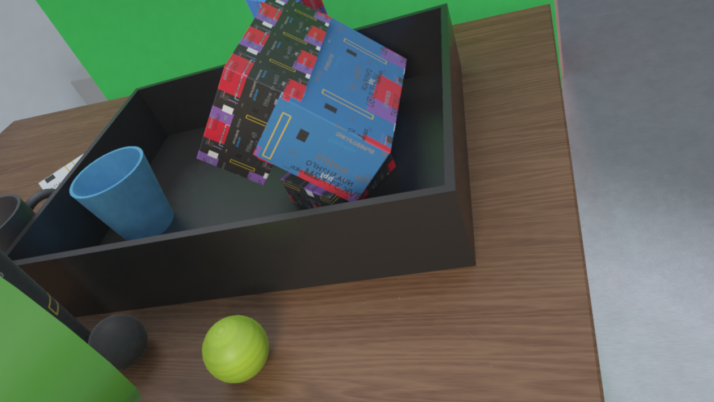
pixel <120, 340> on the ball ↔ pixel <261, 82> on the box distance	22.1 cm.
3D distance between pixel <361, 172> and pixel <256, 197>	14.9 cm.
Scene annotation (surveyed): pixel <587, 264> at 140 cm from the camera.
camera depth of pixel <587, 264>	140 cm.
